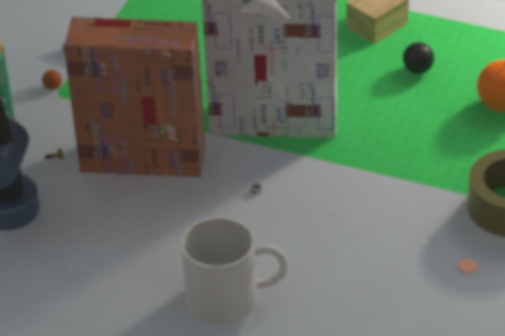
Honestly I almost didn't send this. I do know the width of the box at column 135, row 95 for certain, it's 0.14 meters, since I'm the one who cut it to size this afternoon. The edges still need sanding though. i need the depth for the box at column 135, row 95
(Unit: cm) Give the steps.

True size ≈ 14.0 cm (given)
Opposite edges: (70, 96), (202, 96)
Apparent size = 202 - 70 = 132 px
Focal length ≈ 1770 px
Distance = focal length × true size / apparent size = 1770 × 14.0 / 132 = 187.7 cm
